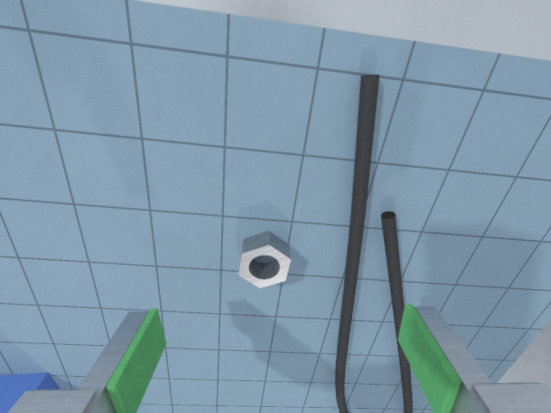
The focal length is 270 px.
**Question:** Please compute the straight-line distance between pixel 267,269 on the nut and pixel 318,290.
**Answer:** 30 mm.

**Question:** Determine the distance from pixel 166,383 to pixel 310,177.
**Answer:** 149 mm.

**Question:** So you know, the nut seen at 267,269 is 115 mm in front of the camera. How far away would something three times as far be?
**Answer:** 345 mm.

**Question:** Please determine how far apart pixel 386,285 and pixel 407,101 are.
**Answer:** 83 mm.

